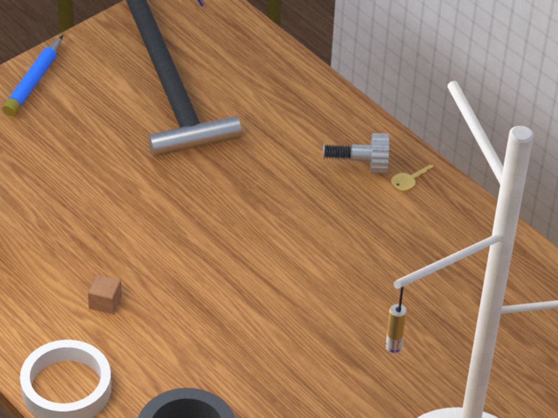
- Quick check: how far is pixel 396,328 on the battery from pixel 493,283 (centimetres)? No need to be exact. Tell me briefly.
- It comes to 17 cm.
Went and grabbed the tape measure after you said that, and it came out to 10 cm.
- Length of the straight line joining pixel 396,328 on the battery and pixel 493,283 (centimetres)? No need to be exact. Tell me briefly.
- Straight line: 10 cm.
